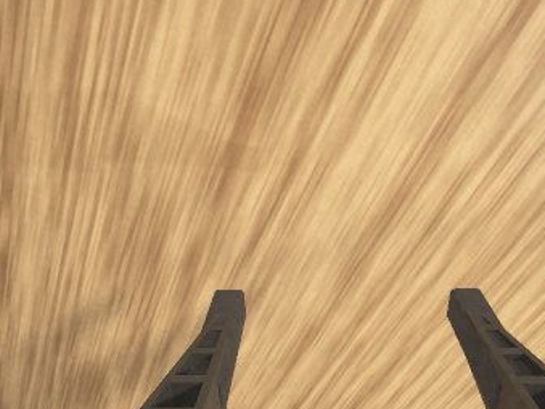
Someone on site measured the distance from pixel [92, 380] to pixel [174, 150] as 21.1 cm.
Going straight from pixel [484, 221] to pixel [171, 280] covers 19.7 cm.
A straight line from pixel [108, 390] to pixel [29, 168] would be 18.9 cm long.
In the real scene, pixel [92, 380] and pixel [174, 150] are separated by 21.1 cm, point to point.
